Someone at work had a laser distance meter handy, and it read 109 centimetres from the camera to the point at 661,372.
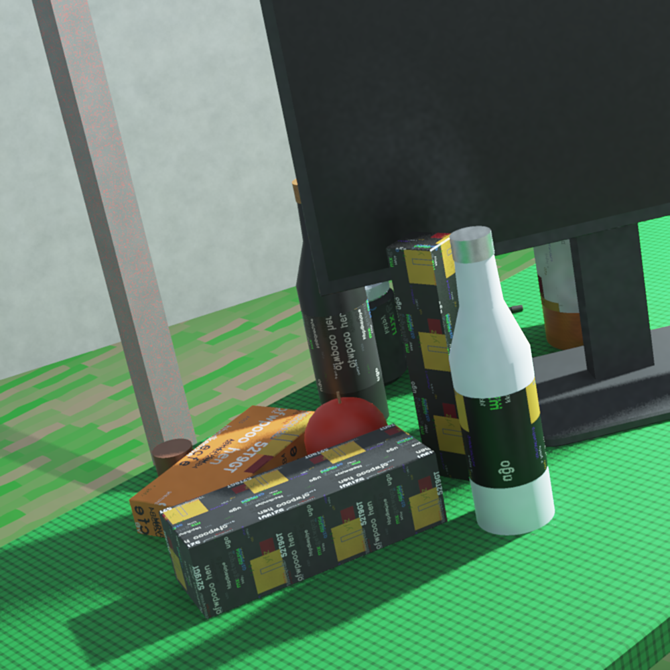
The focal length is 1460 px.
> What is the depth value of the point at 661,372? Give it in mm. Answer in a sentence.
No need to estimate: it's 1090 mm.
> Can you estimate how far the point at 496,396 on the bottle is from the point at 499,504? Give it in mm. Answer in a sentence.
It comes to 76 mm.
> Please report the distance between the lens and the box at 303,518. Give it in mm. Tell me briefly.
914 mm from the camera.
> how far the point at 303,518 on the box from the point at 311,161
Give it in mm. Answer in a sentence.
It comes to 249 mm.
